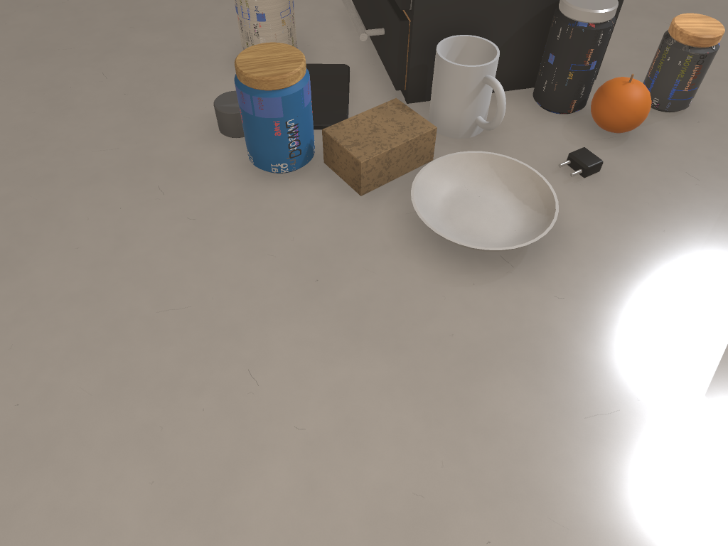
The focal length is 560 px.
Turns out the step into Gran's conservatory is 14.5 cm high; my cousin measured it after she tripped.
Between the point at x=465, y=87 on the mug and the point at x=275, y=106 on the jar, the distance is 21.9 cm.
